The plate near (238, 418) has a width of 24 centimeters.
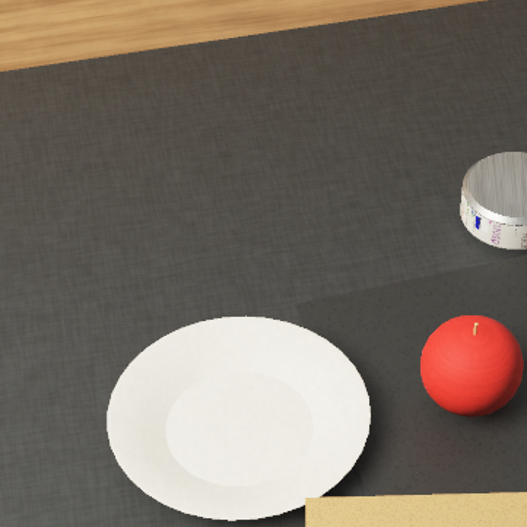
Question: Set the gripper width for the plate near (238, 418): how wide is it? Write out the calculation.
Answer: Actual size ≈ 24.0 cm (your figure)
Answer: 24.0 cm
